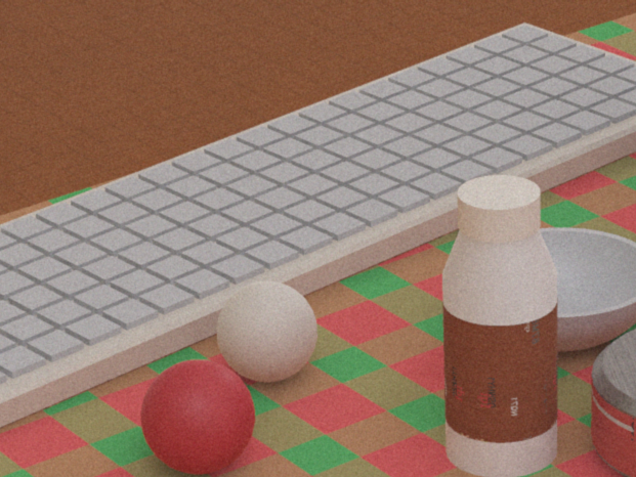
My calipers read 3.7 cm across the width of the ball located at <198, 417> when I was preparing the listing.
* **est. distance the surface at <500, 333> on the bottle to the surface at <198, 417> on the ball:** 10.1 cm
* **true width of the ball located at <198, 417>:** 3.7 cm
